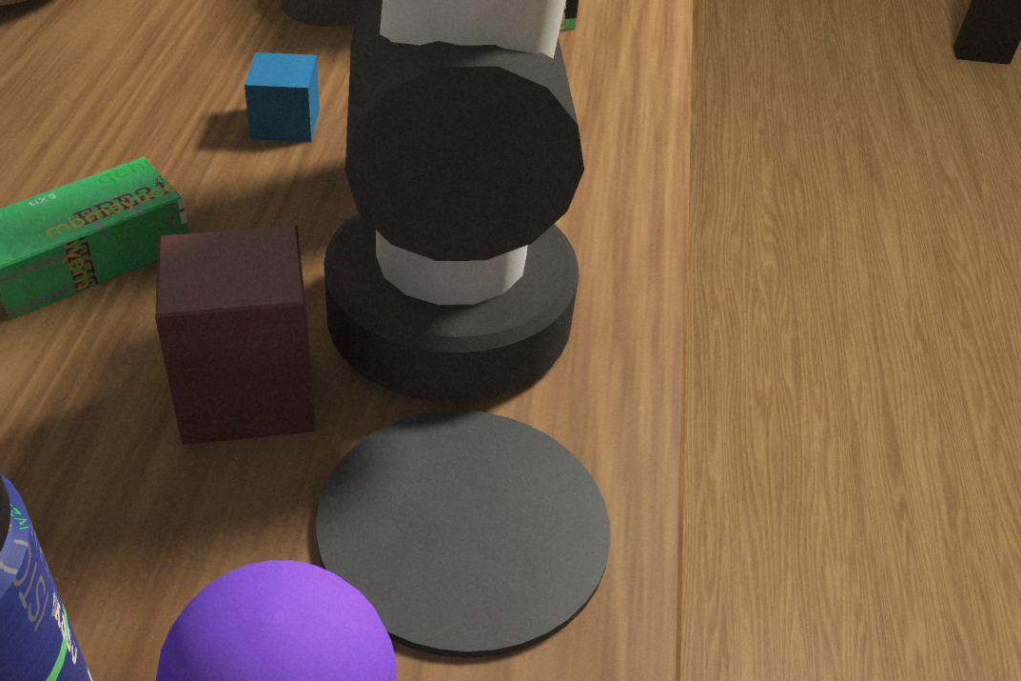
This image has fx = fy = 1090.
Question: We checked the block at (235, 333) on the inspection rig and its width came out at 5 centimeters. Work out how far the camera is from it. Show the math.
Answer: Physical span = 5.0 cm, as given
Endpoints: (160, 341), (307, 329)
Span in the image = sqrt((307 - 160)**2 + (341 - 329)**2) = 147 px
Distance from the camera = focal length * physical span / span in the image = 1090 * 5.0 / 147 = 37.1 cm
